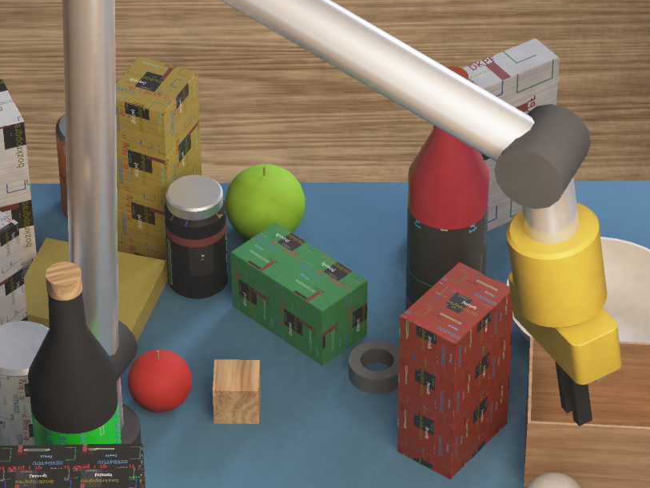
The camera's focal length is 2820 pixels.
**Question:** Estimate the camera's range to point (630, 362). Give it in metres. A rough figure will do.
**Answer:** 2.6

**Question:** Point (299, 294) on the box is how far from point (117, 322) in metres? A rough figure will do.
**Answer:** 0.2

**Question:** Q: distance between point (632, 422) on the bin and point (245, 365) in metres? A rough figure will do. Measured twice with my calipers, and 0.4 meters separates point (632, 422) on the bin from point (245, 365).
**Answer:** 0.4

